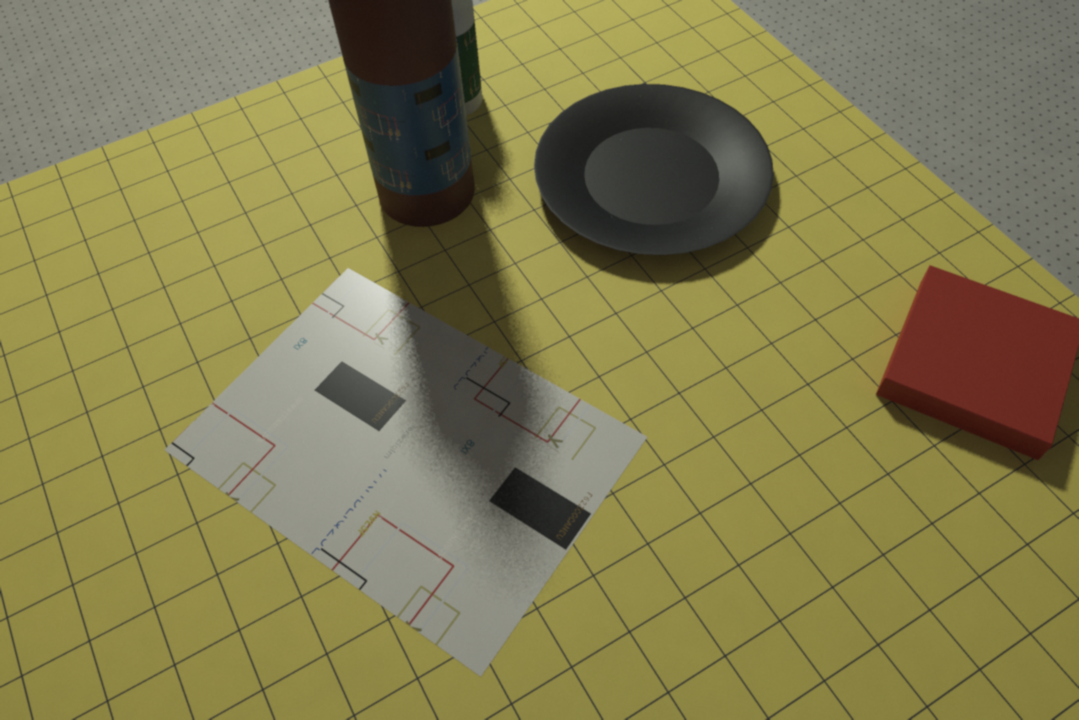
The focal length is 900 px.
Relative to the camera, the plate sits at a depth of 817 millimetres.
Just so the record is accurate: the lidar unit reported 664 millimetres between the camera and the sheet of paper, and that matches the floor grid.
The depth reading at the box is 669 millimetres.
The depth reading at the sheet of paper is 664 millimetres.
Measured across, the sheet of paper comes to 208 millimetres.
